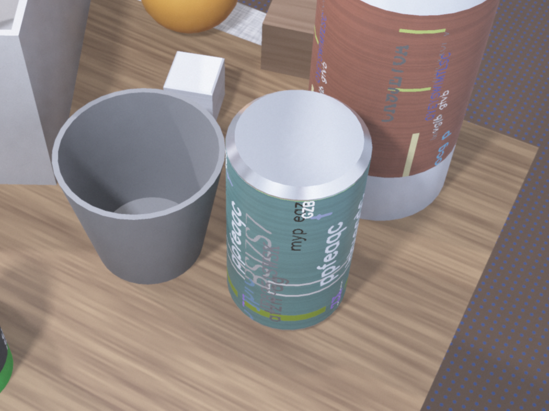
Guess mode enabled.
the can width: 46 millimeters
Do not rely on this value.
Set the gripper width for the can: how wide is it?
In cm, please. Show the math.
Depth ≈ 41.2 cm
Edges: (226, 210), (361, 210)
Apparent span = 361 - 226 = 135 px
Focal length ≈ 880 px
True span = depth · apparent span / focal length = 41.2 · 135 / 880 = 6.3 cm
